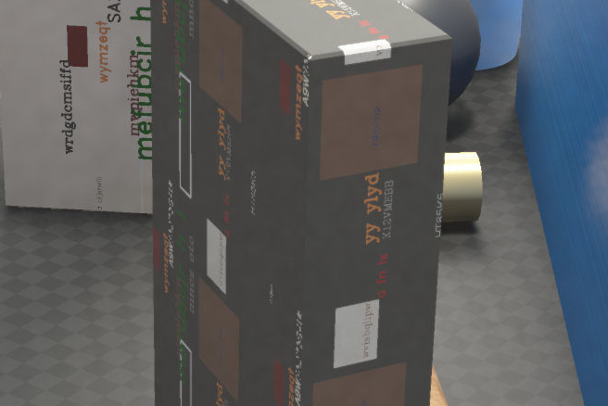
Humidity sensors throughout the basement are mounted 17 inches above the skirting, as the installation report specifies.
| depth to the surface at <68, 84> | 31 inches. |
